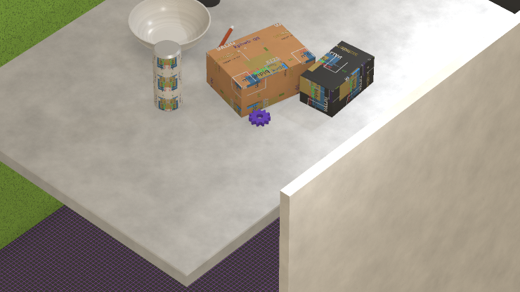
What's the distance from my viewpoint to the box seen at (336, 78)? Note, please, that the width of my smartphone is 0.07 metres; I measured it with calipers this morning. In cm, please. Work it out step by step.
Real span ≈ 9.6 cm
Opposite edges: (320, 59), (354, 98)
Span in the image = √((354 − 320)² + (98 − 59)²) = 52 px
Focal length ≈ 2240 px
Distance from the camera = focal length × real span / span in the image = 2240 × 9.6 / 52 = 413.5 cm
